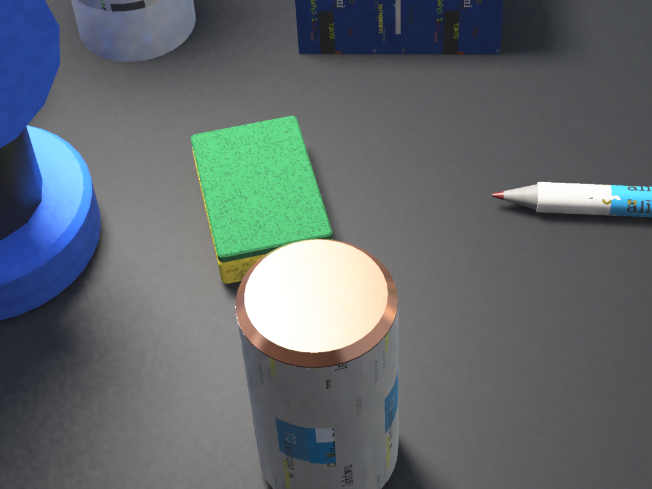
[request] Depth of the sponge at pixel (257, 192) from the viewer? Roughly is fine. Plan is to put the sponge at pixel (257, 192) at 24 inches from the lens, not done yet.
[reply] 27 inches.
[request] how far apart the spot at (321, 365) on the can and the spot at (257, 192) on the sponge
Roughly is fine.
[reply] 8 inches.
